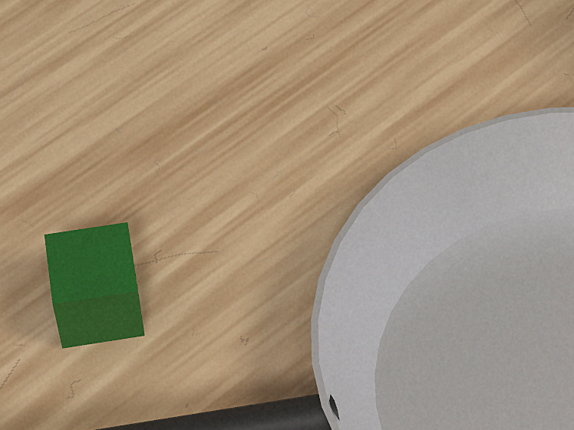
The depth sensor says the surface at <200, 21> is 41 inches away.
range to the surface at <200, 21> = 41 inches
